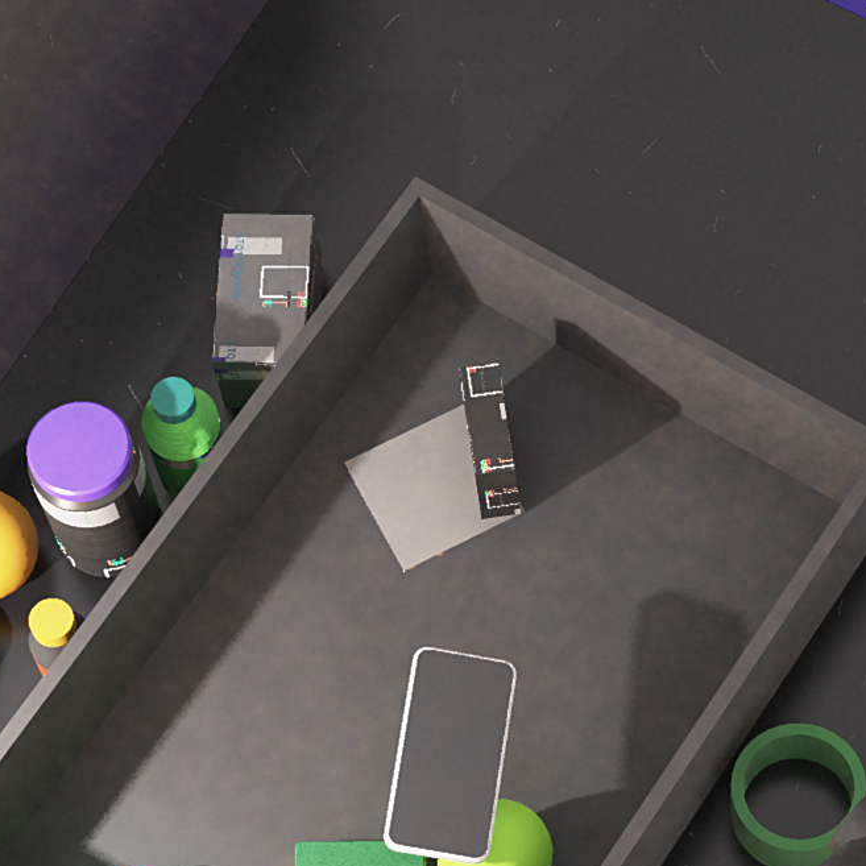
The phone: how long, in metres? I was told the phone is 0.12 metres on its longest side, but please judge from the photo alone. About 0.15 metres.
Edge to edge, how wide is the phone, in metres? About 0.07 metres.
